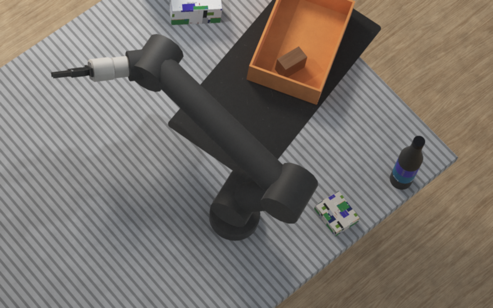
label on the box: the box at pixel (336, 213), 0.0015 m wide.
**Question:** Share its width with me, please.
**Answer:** Roughly 0.08 m. The 0.0015 m figure must have the wrong number or unit.

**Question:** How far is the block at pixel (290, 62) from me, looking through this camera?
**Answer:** 3.62 m.

